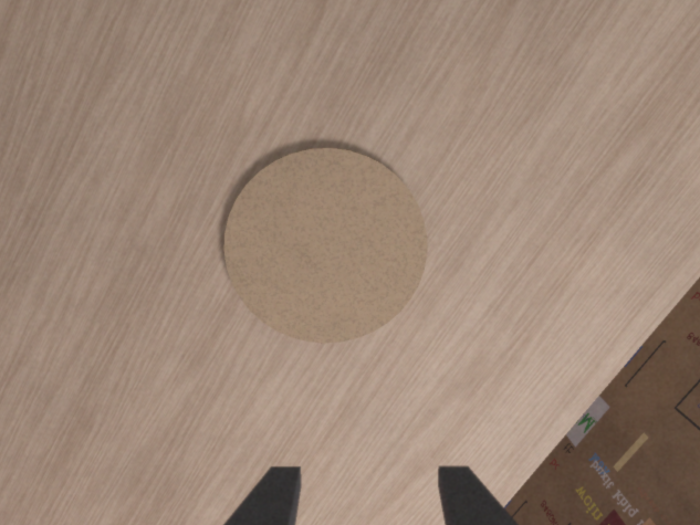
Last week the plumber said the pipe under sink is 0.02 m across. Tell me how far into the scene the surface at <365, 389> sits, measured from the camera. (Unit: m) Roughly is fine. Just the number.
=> 0.27
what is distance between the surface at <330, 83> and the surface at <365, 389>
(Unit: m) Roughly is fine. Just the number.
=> 0.16
